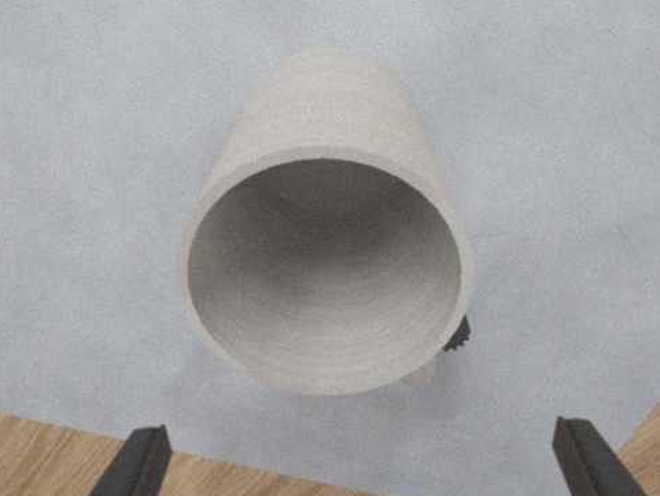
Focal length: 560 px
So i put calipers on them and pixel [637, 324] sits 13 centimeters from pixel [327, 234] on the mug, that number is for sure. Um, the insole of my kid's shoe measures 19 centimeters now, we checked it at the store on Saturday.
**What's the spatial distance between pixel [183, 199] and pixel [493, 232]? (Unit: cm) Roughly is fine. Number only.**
11

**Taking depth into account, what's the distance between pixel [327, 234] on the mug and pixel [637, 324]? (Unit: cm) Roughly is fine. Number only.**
13

